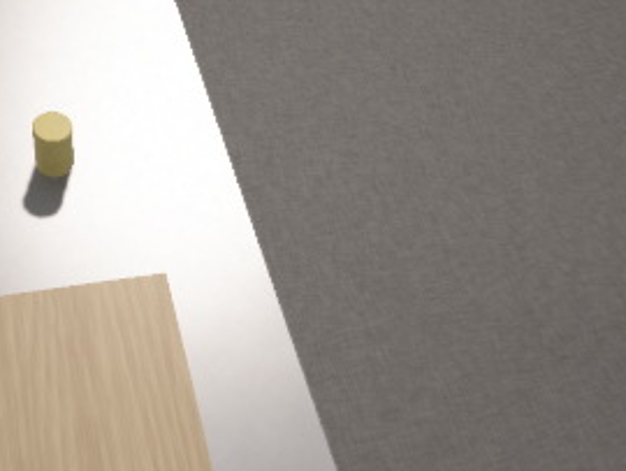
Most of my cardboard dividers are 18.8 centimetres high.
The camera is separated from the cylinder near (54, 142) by 41.9 centimetres.
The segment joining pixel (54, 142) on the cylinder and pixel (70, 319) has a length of 9.9 centimetres.
